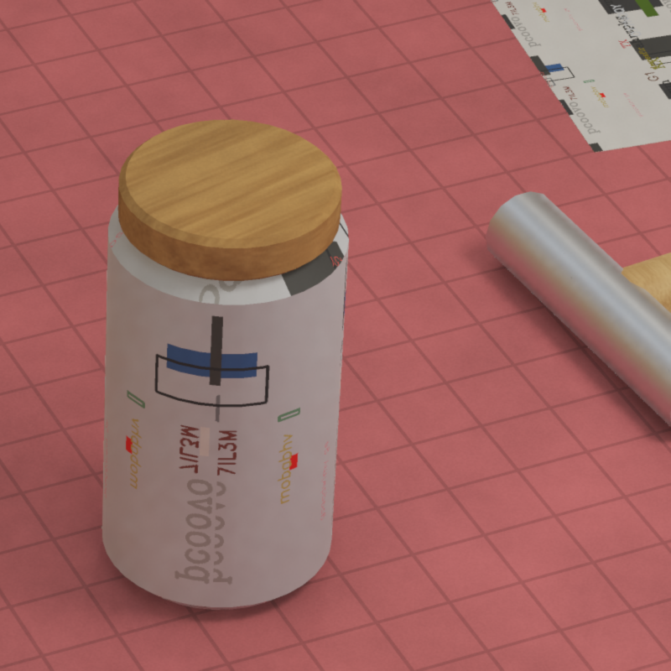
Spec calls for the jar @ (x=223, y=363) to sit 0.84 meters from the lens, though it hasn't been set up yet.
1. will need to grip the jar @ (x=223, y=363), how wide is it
0.07 meters
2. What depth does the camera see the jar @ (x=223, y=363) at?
1.36 meters
